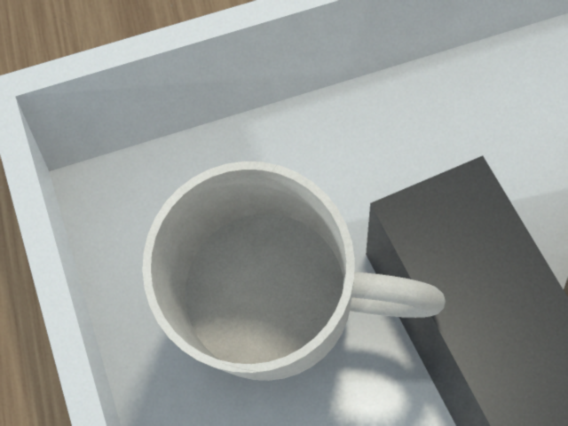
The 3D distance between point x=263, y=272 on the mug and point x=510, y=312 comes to 11 centimetres.
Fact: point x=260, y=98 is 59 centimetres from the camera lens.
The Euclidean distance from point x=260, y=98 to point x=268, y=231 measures 9.1 centimetres.
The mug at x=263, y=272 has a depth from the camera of 52.3 centimetres.
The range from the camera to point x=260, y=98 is 59 centimetres.
